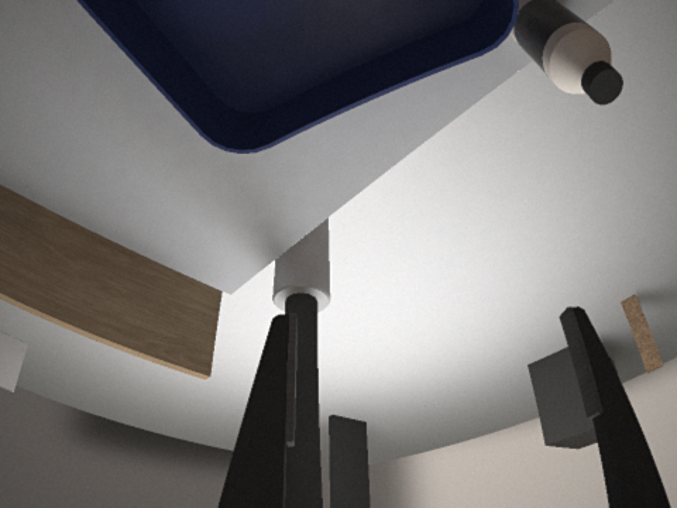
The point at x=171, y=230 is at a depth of 521 millimeters.
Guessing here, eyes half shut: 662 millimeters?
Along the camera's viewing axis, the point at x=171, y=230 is 521 millimeters out.
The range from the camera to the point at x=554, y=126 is 1132 millimeters.
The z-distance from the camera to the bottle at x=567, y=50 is 241 millimeters.
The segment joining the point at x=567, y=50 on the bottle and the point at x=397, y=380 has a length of 2643 millimeters.
